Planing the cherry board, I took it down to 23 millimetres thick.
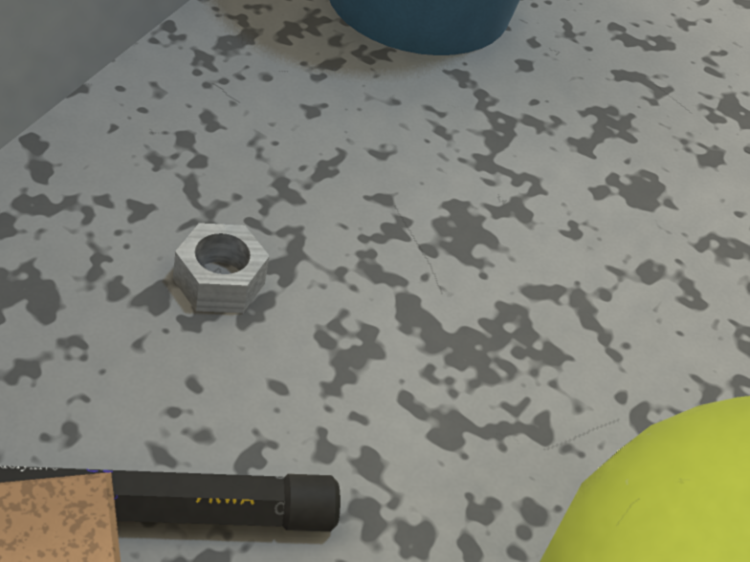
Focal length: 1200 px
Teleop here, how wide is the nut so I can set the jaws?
roughly 18 millimetres
